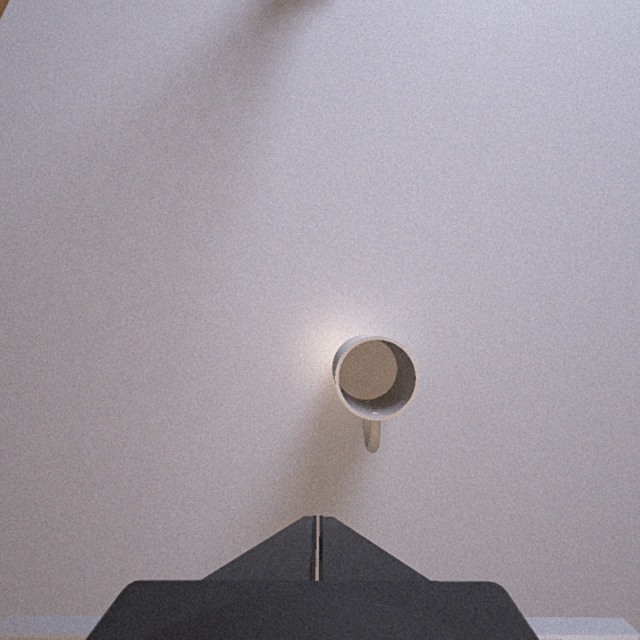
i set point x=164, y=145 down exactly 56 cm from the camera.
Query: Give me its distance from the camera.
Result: 56 cm.
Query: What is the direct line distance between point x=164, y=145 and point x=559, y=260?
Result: Around 42.9 cm.
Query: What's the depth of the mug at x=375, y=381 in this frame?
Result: Around 55.2 cm.
